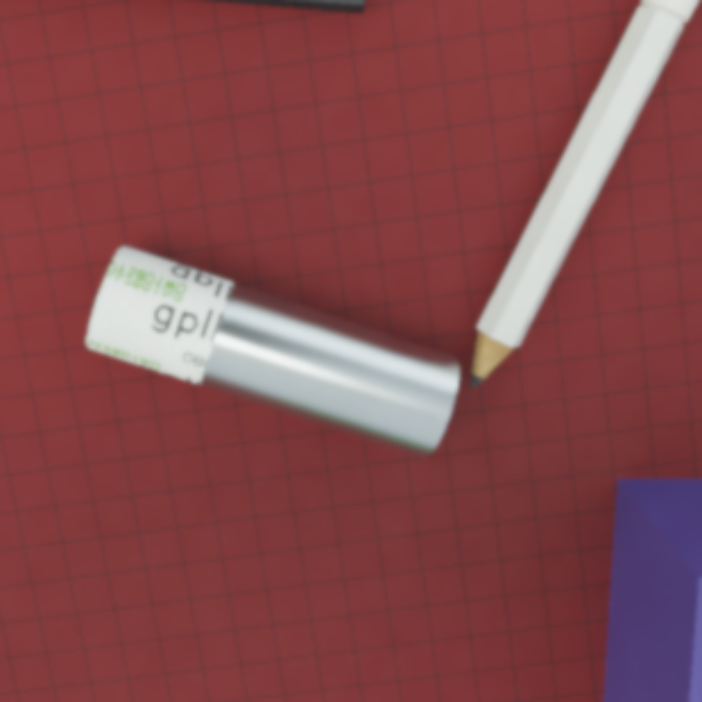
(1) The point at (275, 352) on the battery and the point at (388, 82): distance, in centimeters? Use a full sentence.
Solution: The 3D distance between the point at (275, 352) on the battery and the point at (388, 82) comes to 5.8 cm.
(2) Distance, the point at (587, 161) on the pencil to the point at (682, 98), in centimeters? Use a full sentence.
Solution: A straight line from the point at (587, 161) on the pencil to the point at (682, 98) would be 2.5 cm long.
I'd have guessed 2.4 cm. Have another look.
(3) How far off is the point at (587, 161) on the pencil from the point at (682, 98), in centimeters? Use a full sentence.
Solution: The 3D distance between the point at (587, 161) on the pencil and the point at (682, 98) comes to 2.5 cm.
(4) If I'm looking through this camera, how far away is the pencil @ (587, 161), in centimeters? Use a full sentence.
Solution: The pencil @ (587, 161) has a depth from the camera of 18.3 cm.
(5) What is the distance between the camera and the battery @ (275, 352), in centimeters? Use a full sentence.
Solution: The camera sees the battery @ (275, 352) at a depth of 17.8 cm.
